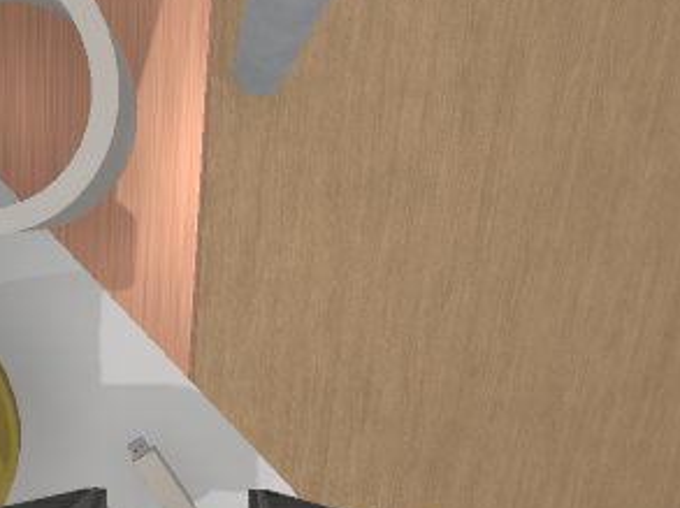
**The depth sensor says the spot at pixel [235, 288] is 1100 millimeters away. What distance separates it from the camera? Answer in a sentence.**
Measured from the camera, the spot at pixel [235, 288] is 1100 millimeters away.

